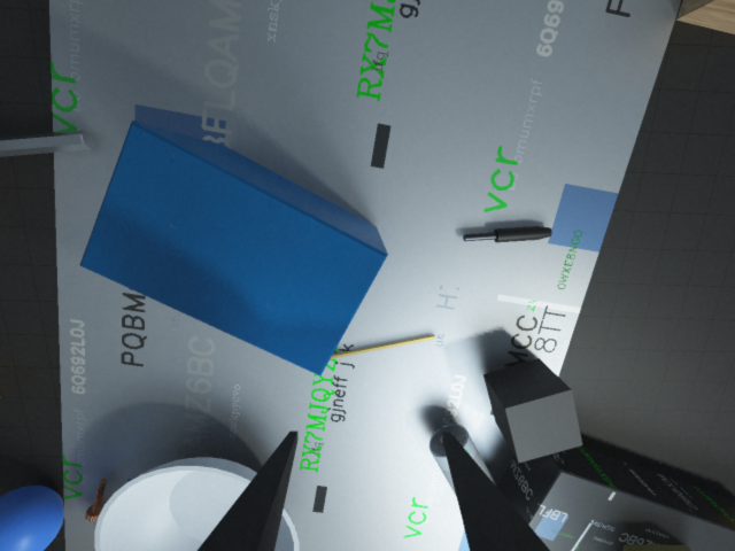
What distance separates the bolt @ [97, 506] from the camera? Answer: 24.1 centimetres
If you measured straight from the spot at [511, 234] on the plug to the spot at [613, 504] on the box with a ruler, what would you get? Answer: 16.6 centimetres
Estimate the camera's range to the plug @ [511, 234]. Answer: 20.3 centimetres
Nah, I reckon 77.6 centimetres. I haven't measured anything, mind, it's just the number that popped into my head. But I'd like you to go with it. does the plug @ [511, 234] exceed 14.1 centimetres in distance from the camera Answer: Yes
